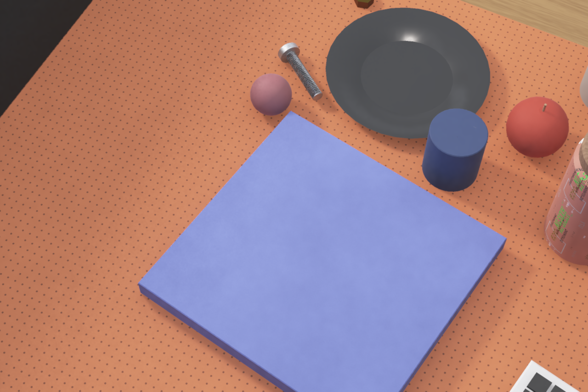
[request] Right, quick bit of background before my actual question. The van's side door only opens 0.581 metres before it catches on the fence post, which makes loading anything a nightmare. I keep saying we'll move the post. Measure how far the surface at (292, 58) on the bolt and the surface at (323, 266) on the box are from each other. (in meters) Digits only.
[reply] 0.25
